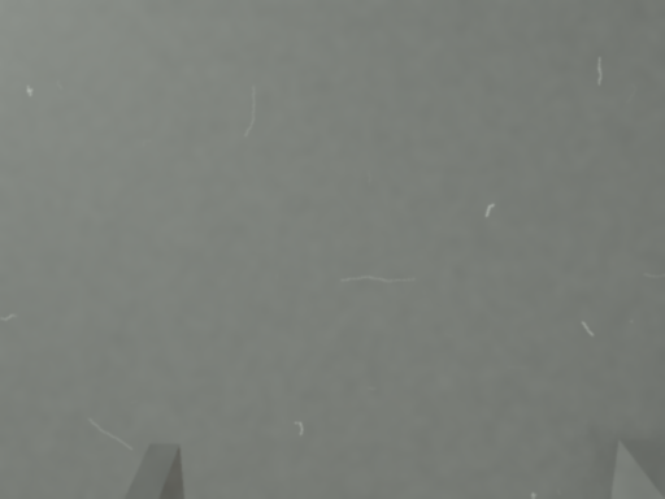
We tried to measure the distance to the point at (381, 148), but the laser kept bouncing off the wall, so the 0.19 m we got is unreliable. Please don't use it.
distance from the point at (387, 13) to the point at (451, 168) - 0.04 m
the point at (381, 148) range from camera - 0.17 m
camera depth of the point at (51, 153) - 0.17 m
